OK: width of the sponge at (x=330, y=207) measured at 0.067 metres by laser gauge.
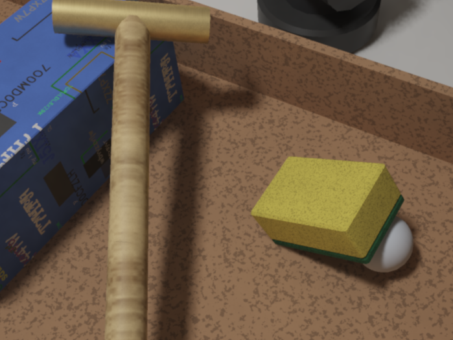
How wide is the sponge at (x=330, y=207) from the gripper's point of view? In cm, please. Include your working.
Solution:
Physical size = 6.7 cm, as given
No estimate is needed, so the answer is 6.7 cm.
